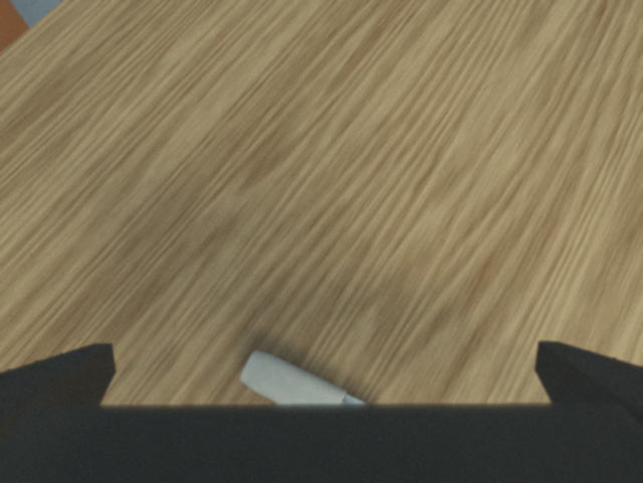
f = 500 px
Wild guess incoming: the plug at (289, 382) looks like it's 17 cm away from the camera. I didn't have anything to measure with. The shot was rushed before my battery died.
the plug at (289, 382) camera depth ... 17.5 cm
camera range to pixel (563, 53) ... 24.8 cm
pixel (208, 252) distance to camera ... 21.3 cm
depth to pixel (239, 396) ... 18.5 cm
